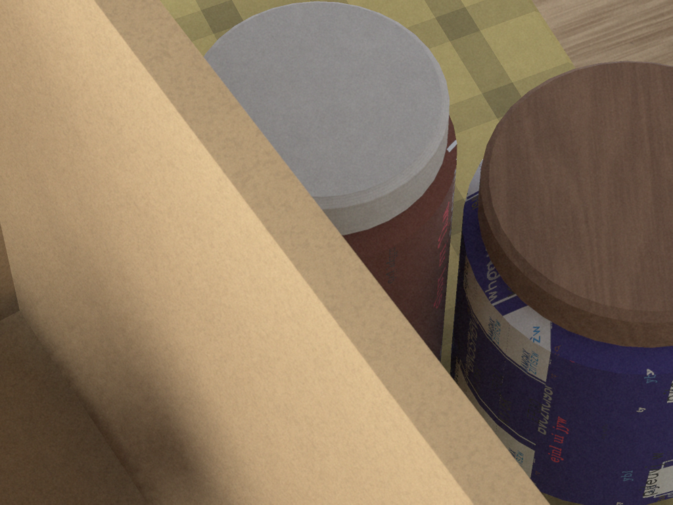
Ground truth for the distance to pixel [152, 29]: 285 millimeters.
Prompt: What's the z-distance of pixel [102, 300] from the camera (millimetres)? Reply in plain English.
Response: Relative to the camera, pixel [102, 300] sits at a depth of 370 millimeters.

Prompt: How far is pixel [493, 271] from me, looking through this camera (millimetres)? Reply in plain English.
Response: The camera sees pixel [493, 271] at a depth of 385 millimeters.

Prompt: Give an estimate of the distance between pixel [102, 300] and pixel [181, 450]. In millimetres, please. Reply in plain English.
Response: As the crow flies, pixel [102, 300] to pixel [181, 450] is 28 millimeters.

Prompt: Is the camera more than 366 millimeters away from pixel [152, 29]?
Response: No

